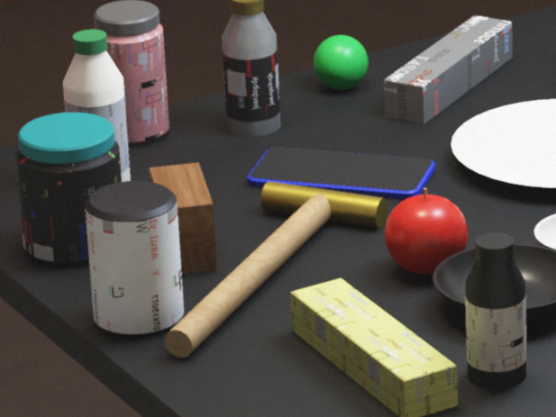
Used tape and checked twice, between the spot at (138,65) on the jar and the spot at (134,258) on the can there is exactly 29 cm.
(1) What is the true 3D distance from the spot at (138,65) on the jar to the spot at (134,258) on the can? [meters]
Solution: 0.29 m
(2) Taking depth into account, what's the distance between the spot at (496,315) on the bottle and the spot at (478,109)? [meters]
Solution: 0.42 m
